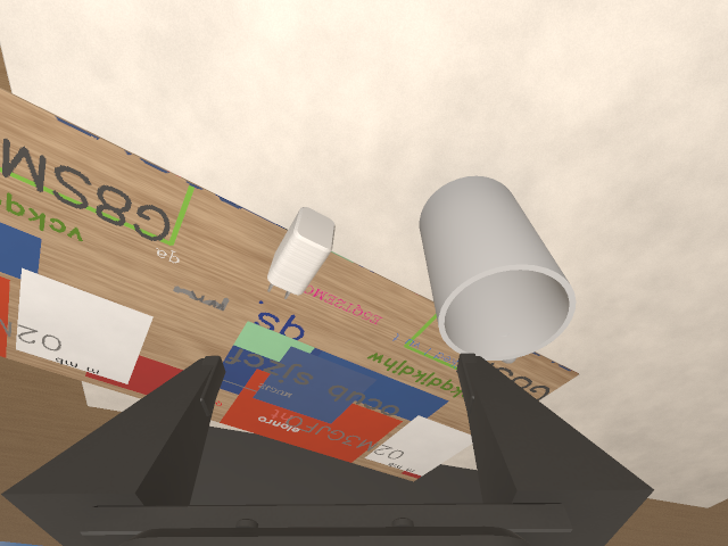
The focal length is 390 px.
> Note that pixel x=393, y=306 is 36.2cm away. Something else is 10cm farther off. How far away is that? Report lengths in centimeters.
Going by the figure you gave, it's 46.2cm.
